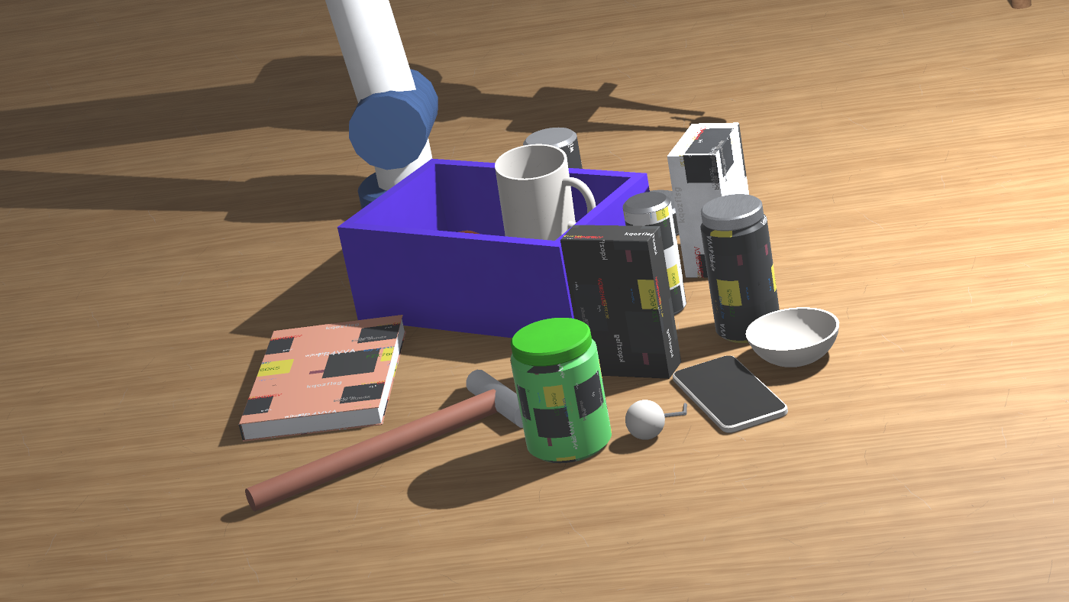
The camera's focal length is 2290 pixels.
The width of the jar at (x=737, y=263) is 0.07 metres.
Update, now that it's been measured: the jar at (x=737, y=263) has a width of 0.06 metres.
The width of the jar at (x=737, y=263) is 0.06 metres.
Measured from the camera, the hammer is 2.03 metres away.
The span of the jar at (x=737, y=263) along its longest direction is 0.12 metres.
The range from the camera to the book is 2.16 metres.
